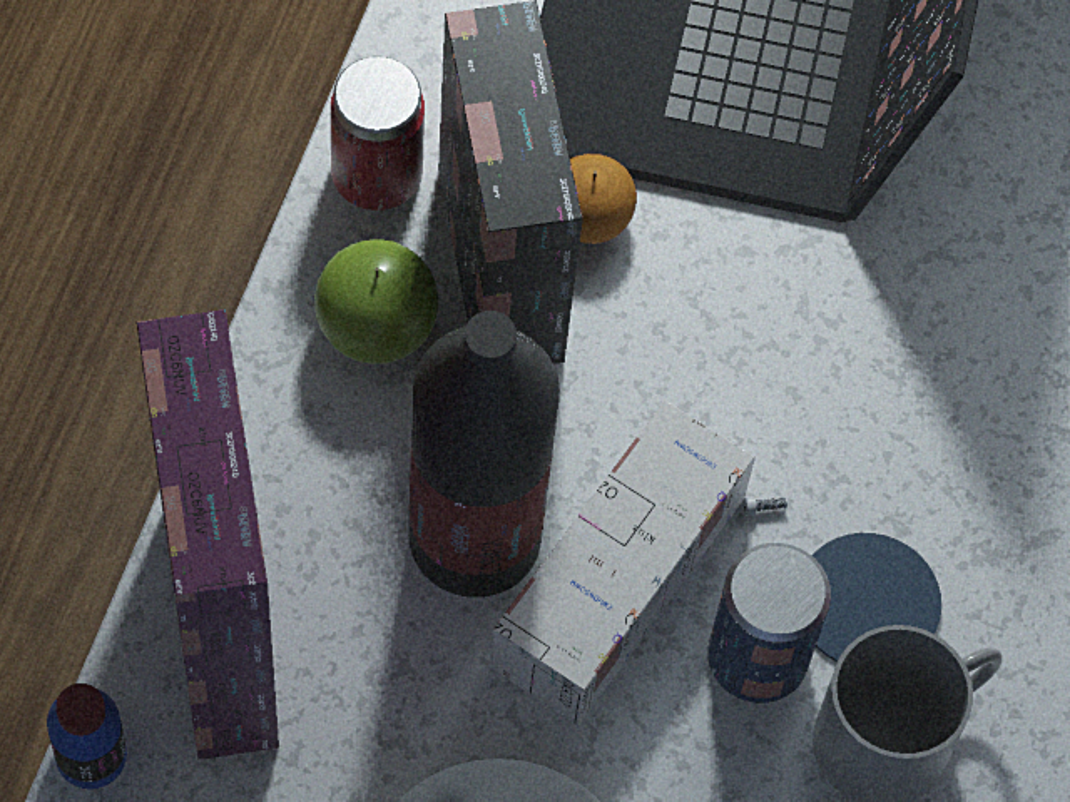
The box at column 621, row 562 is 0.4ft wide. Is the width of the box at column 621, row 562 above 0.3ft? yes
